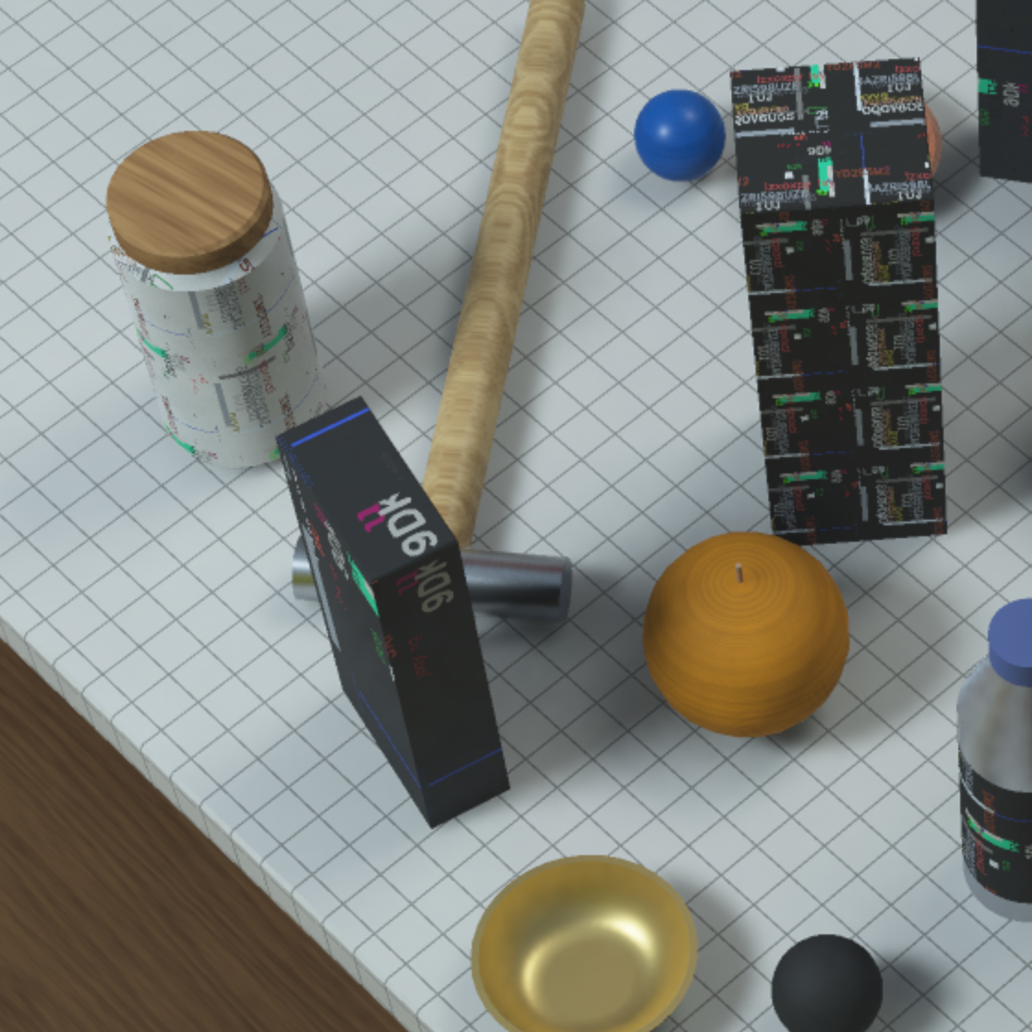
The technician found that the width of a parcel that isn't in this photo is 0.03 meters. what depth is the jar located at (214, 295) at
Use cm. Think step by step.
True size: about 6.7 cm
Opposite edges: (134, 319), (298, 278)
Size in pixels = sqrt((298 - 134)^2 + (319 - 278)^2) = 169 px
Focal length: about 4220 px
Depth = focal length * true size / size in pixels = 4220 * 6.7 / 169 = 167.3 cm
